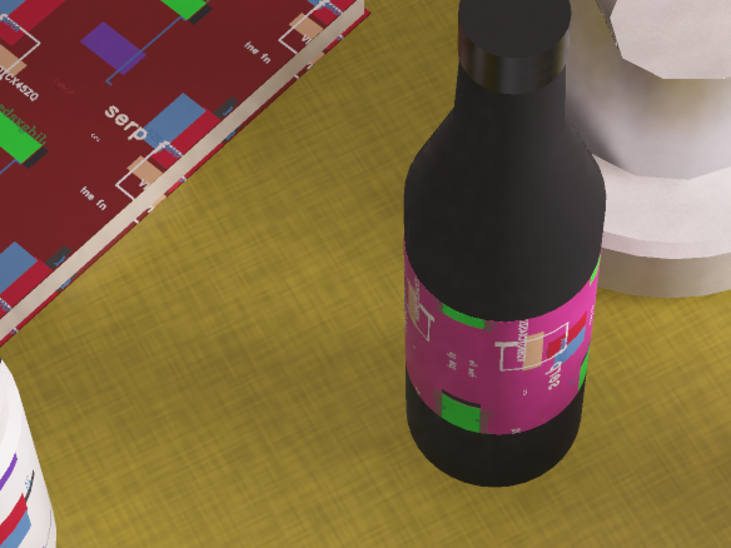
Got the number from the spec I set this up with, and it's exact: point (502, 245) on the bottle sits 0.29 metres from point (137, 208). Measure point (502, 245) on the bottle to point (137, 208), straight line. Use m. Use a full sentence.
Measured in 3D, the distance from point (502, 245) on the bottle to point (137, 208) is 0.29 metres.
